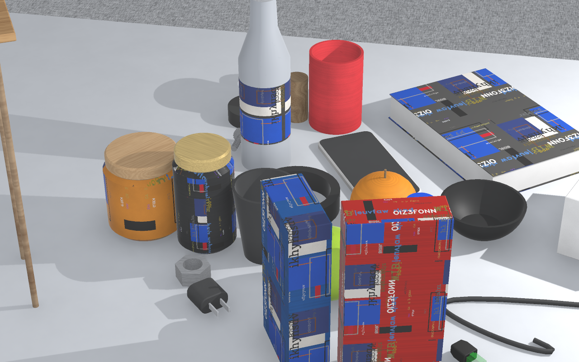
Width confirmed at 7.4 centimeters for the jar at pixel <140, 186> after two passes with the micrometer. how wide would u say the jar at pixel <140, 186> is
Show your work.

Physical size ~ 7.4 cm (your figure)
No estimate is needed, so the answer is 7.4 cm.
